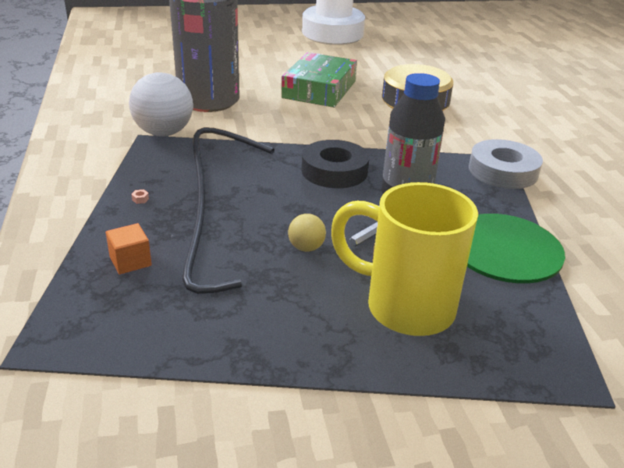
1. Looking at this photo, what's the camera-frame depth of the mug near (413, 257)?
440 mm
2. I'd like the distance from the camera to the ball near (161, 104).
675 mm
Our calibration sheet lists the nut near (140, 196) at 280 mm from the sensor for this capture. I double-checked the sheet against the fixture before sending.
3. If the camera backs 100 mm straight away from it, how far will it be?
380 mm
